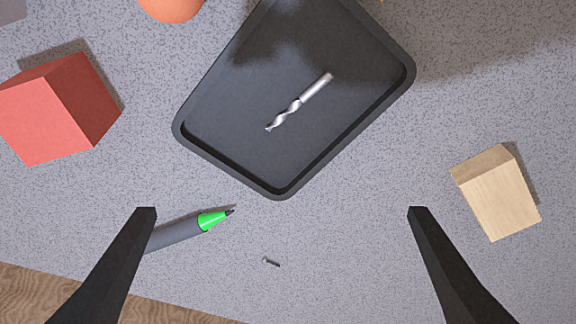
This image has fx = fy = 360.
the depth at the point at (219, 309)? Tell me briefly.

The camera is 40.6 centimetres from the point at (219, 309).

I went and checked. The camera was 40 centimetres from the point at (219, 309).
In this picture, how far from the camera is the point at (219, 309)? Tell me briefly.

That's given as 40 centimetres.

